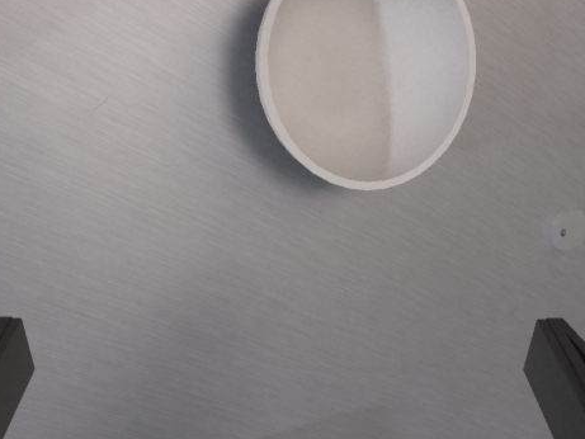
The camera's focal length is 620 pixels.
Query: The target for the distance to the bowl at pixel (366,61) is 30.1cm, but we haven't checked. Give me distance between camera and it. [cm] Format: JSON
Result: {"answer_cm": 24.6}
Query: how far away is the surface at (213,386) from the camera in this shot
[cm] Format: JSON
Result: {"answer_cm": 24.8}
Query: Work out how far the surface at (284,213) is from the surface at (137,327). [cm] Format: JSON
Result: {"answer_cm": 7}
